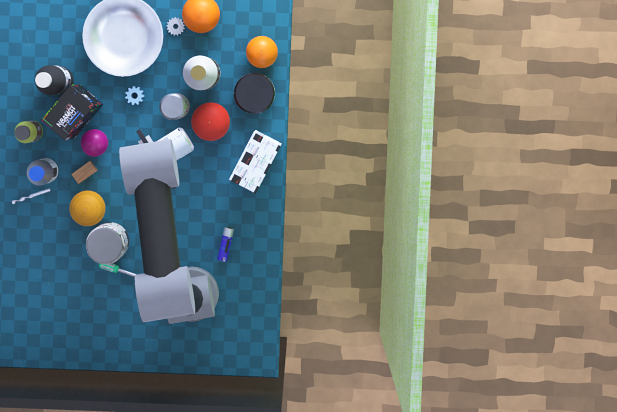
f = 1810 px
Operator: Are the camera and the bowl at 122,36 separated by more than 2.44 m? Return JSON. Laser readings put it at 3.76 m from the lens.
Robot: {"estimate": true}
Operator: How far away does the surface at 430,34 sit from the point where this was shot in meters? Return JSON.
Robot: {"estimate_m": 3.26}
